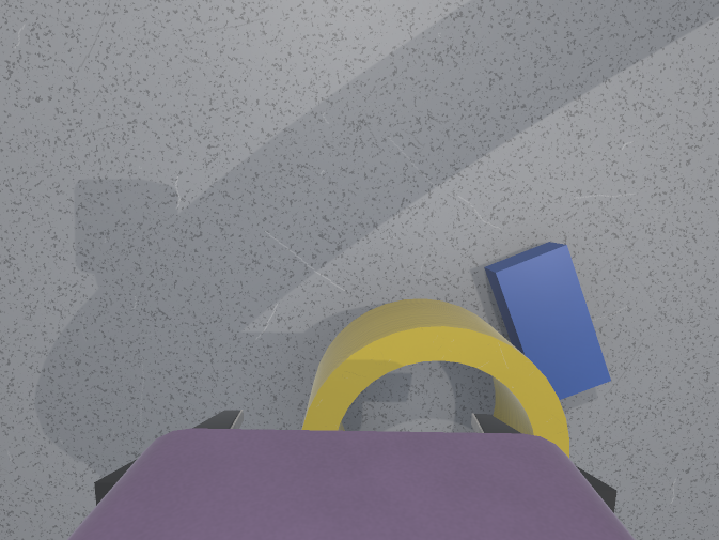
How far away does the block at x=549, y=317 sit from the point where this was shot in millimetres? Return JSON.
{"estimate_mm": 186}

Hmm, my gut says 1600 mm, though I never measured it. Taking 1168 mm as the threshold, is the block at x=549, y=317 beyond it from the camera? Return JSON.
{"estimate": false}

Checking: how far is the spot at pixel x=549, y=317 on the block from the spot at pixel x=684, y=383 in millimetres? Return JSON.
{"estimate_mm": 86}

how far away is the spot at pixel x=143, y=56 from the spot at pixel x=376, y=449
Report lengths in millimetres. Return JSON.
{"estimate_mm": 187}

